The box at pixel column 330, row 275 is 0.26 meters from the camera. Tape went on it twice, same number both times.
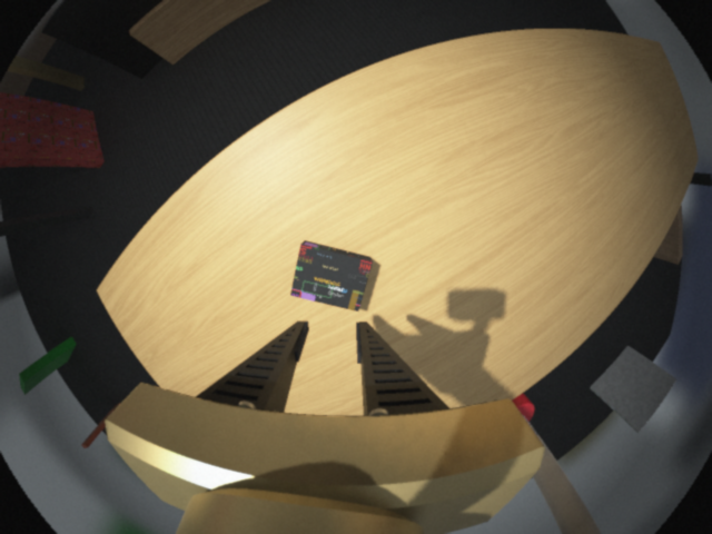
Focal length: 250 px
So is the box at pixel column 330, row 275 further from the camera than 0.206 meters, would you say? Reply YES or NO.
YES
